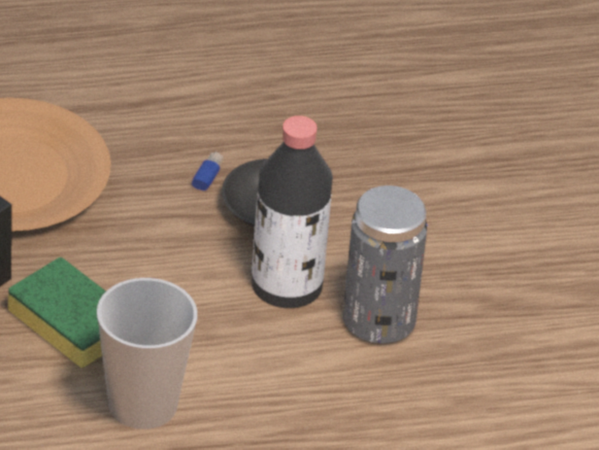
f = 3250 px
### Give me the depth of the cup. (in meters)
roughly 2.8 meters

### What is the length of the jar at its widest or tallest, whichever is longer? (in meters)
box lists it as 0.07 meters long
0.07 meters

